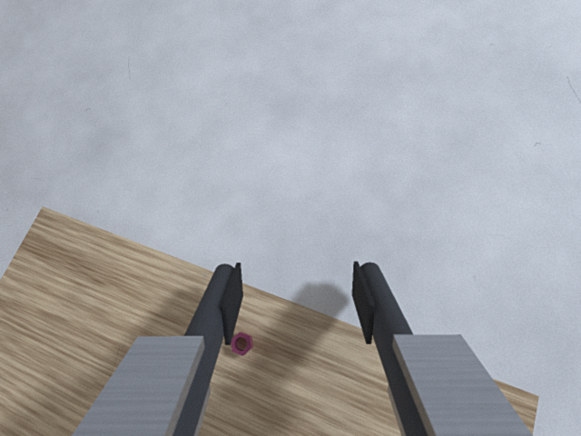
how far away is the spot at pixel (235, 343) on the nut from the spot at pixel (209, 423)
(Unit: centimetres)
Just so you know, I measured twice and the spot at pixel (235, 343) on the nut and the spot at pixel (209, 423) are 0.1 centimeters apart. Roughly 3.8 centimeters. The 0.1 centimeters figure must have the wrong number or unit.
